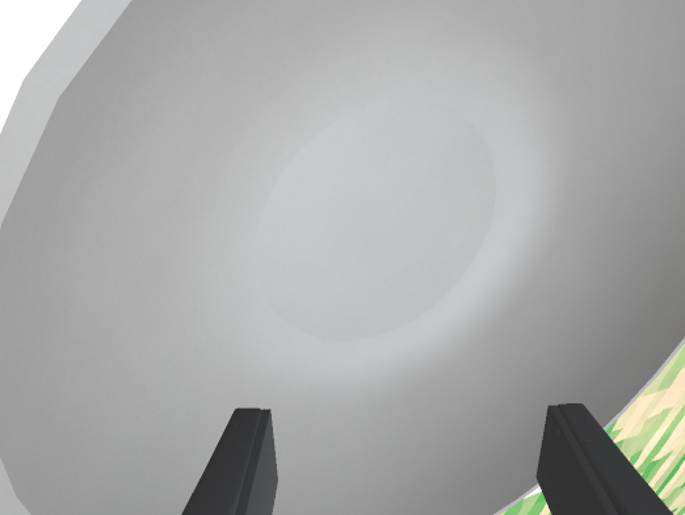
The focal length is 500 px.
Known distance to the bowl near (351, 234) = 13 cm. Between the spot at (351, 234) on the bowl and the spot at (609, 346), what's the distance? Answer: 9.4 cm
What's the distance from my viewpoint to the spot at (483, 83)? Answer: 12.2 cm
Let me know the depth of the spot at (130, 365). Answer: 10 cm
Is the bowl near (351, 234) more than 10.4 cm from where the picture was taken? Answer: Yes
